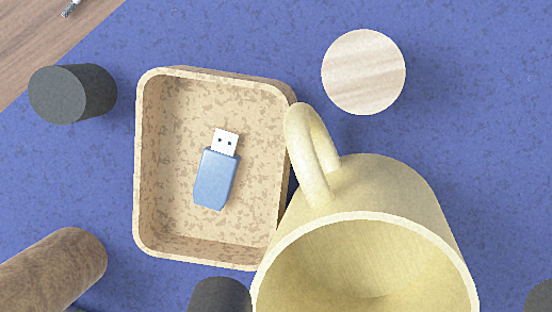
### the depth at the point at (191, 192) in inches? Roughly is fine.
around 10 inches

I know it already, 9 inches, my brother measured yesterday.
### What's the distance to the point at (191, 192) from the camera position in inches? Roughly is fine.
9 inches

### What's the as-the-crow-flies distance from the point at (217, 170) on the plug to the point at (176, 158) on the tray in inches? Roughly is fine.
around 1 inch

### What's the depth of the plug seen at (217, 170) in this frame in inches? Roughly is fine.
around 8 inches

